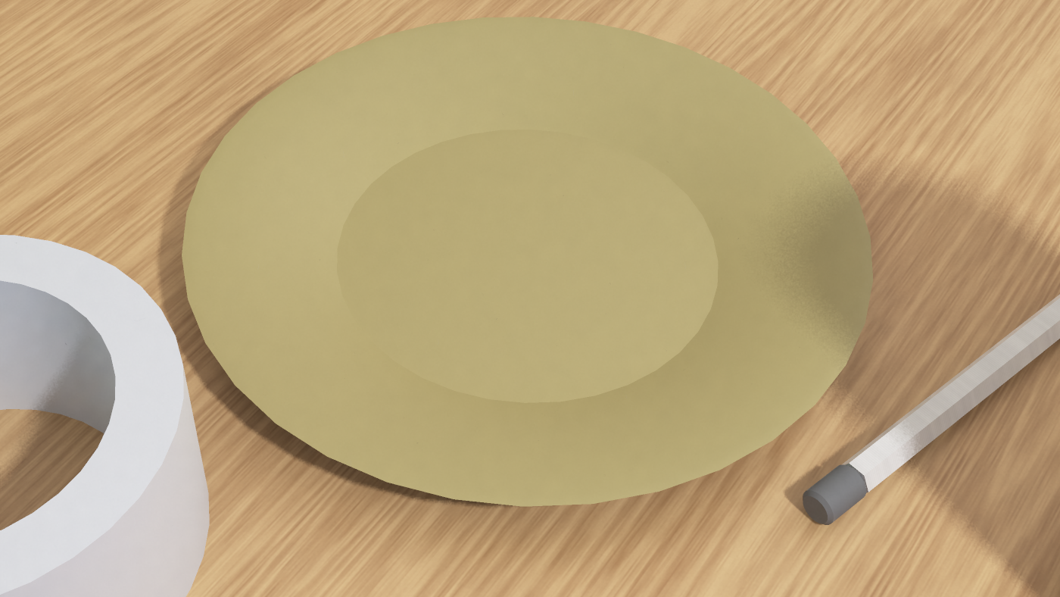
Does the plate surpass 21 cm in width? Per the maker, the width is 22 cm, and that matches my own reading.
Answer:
Yes
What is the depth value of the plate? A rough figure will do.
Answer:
51 cm
